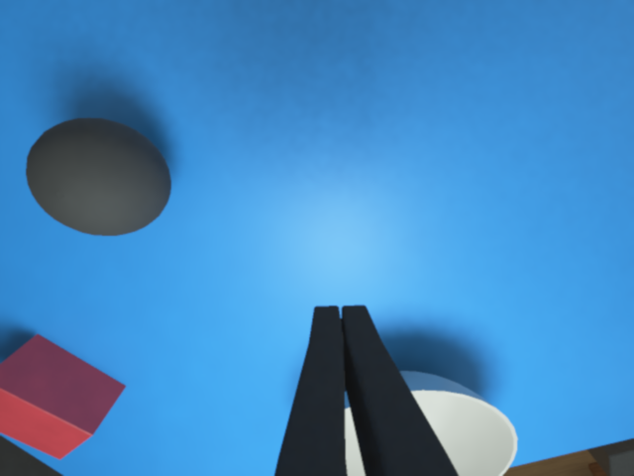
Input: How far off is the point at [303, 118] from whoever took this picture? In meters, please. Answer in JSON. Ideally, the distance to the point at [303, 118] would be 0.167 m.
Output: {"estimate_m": 0.182}
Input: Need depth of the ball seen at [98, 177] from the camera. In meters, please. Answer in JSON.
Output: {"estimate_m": 0.136}
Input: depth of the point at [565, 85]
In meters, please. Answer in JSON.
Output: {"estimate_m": 0.174}
